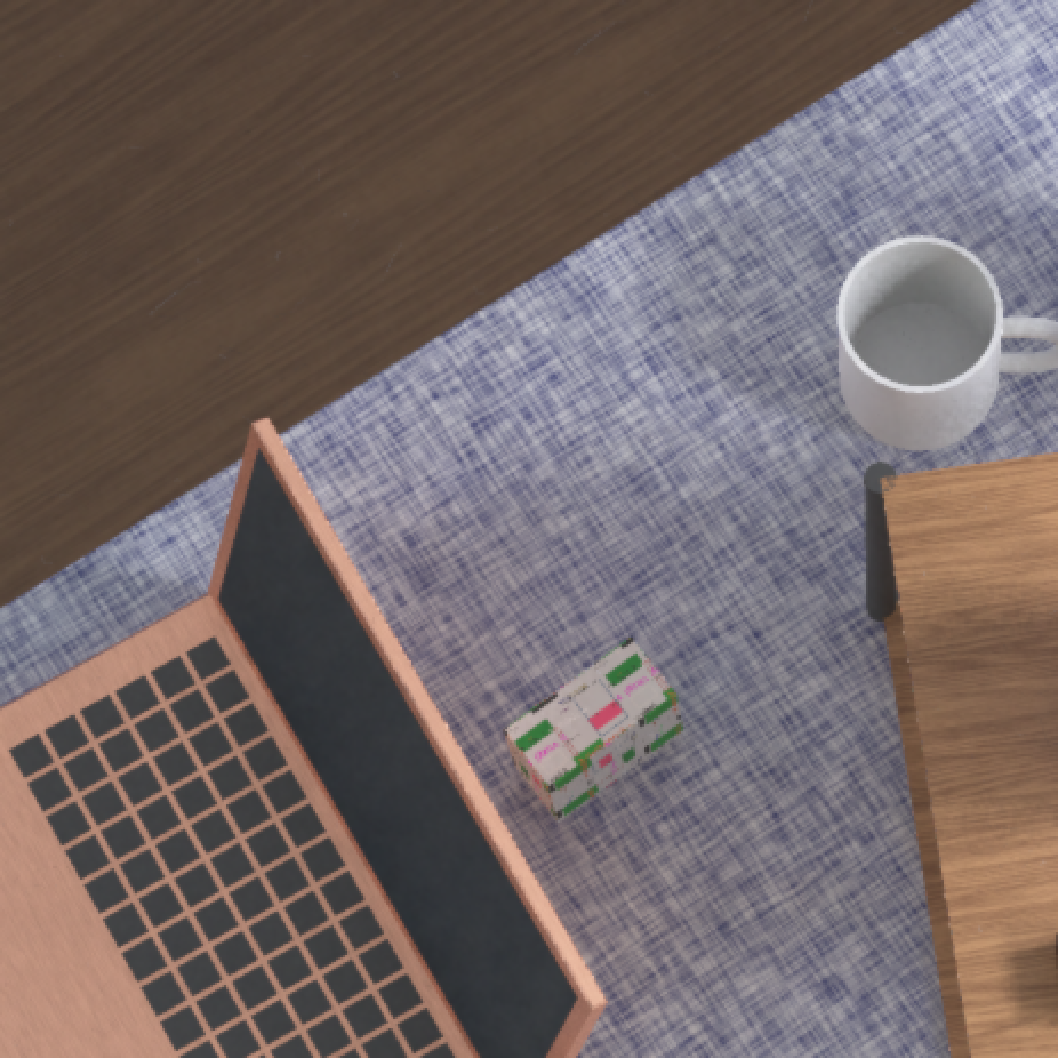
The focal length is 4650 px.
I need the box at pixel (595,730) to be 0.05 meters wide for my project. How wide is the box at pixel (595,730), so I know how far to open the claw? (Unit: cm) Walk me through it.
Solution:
Distance: about 215.2 cm
Edge pixels: (525, 779), (663, 678)
Span in the image = sqrt((663 - 525)^2 + (779 - 678)^2) = 171 px
True span = distance * span in the image / focal length = 215.2 * 171 / 4650 = 7.9 cm
